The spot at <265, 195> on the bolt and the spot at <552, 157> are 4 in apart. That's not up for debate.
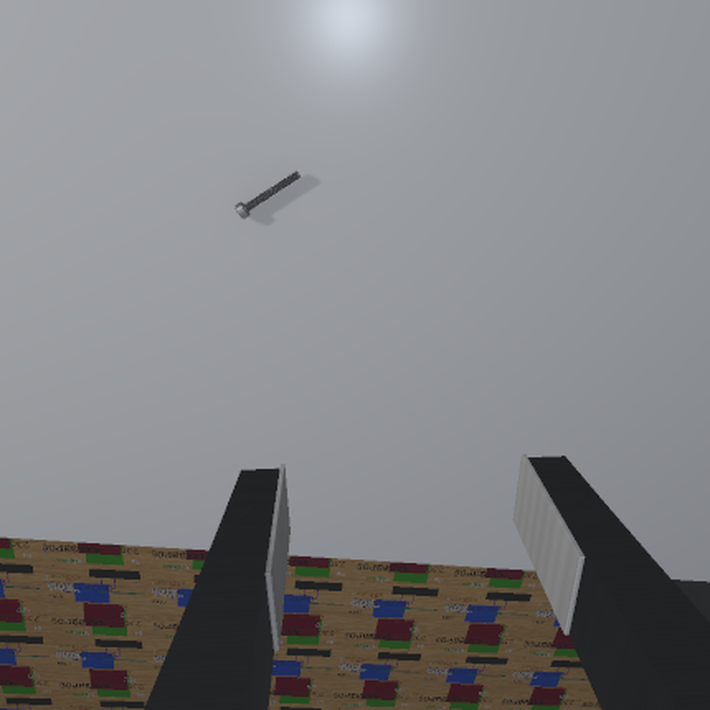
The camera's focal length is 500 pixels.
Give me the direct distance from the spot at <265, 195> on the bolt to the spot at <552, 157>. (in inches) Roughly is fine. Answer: 4
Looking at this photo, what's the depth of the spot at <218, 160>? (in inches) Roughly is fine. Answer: 7
